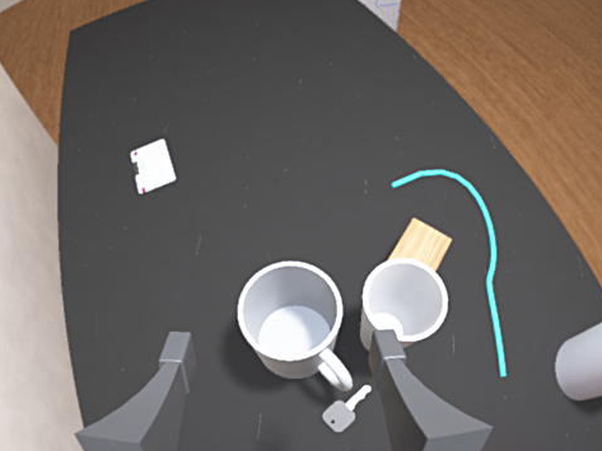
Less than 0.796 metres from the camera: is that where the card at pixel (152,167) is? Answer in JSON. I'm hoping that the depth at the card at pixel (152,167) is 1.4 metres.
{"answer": true}
